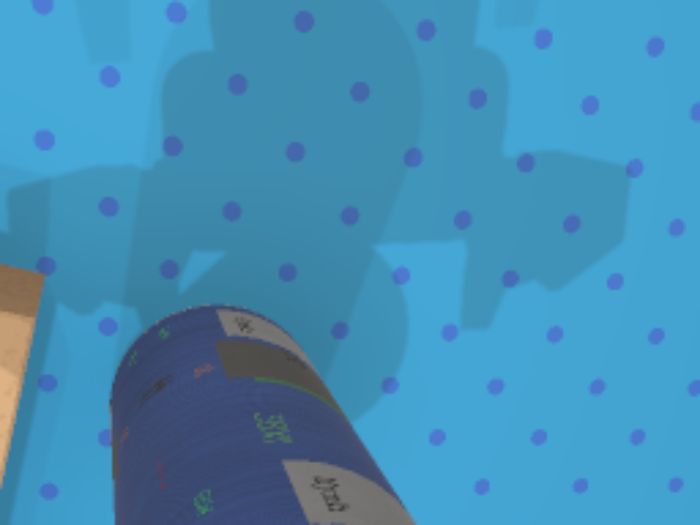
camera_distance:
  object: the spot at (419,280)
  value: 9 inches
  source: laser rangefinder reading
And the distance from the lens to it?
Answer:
9 inches
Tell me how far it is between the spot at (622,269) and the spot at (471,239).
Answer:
1.4 inches
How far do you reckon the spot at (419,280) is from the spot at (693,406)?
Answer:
3 inches
